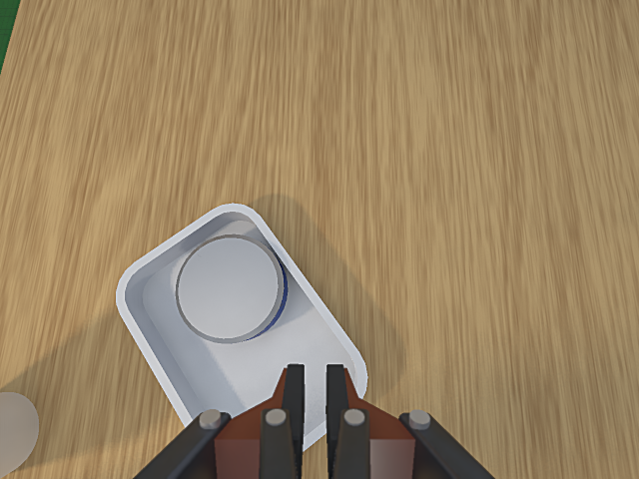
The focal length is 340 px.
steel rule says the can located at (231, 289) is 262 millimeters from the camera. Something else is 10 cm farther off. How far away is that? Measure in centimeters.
36.2 cm.

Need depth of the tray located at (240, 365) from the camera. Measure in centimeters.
28.2 cm.

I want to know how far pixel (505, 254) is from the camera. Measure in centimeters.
30 cm.

